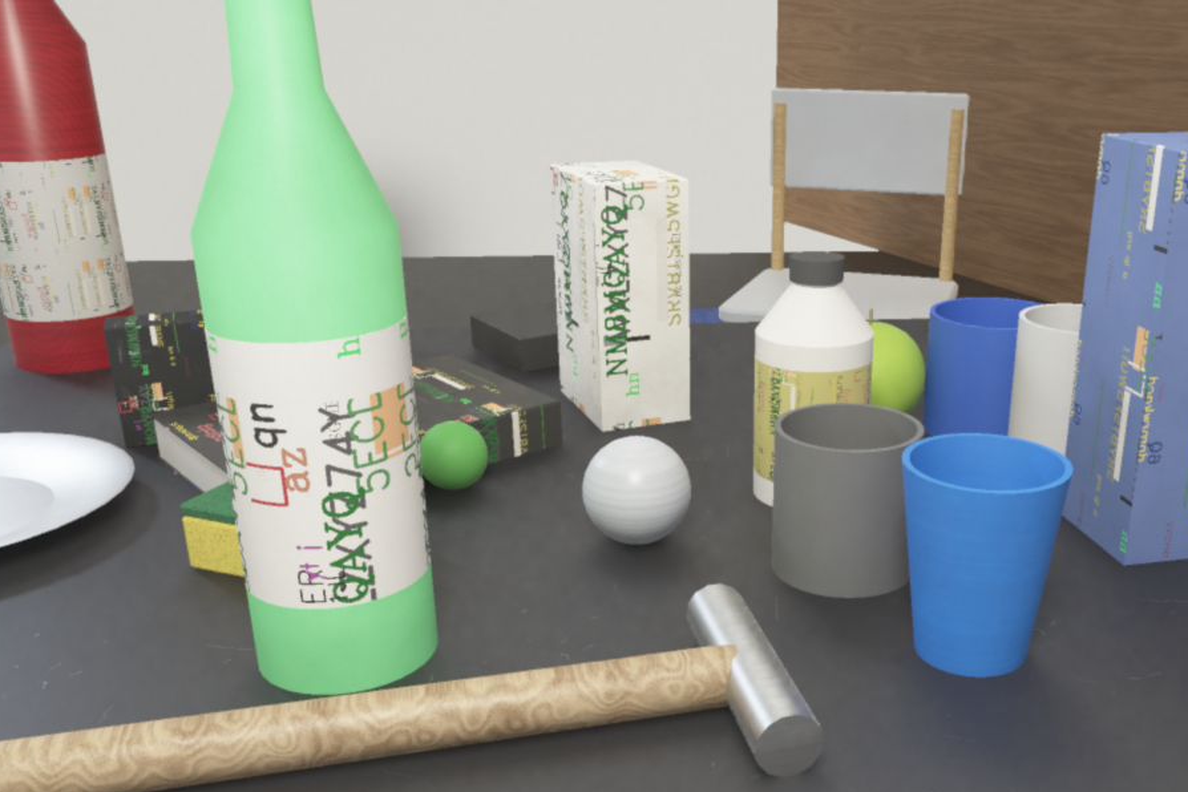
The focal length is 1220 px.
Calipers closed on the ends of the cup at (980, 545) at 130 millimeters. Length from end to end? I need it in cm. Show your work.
True size = 13.0 cm (from the question)
No estimate is needed, so the answer is 13.0 cm.
